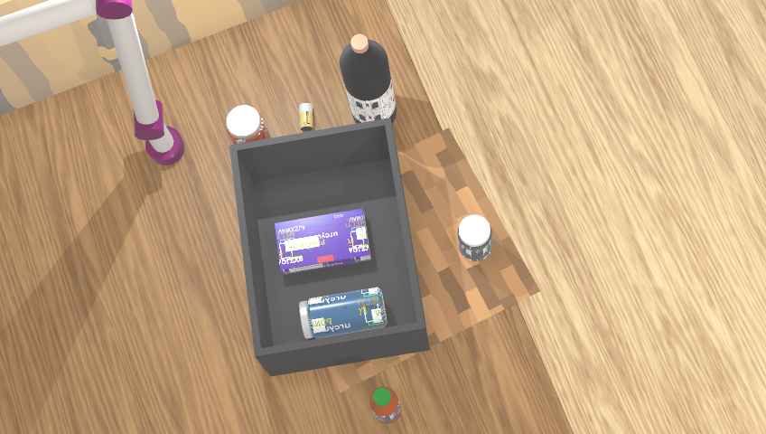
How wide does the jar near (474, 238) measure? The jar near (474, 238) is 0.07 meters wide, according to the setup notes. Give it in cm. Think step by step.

True span: about 7.0 cm (given)
So the width is 7.0 cm.
